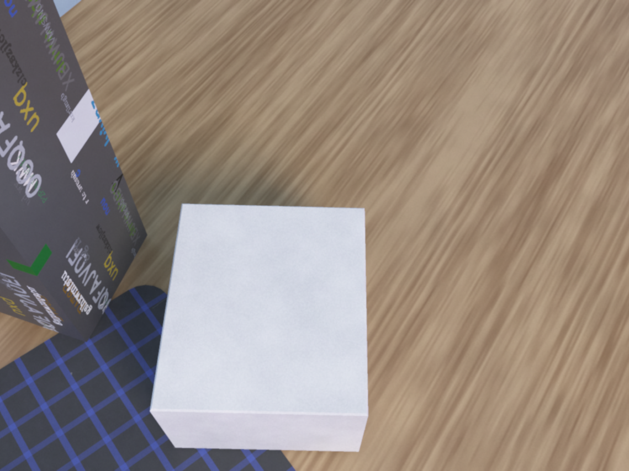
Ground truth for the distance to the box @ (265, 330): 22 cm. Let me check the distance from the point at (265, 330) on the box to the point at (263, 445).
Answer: approx. 4.9 cm
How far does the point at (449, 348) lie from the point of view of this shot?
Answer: approx. 26.7 cm
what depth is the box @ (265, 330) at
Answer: 22 cm
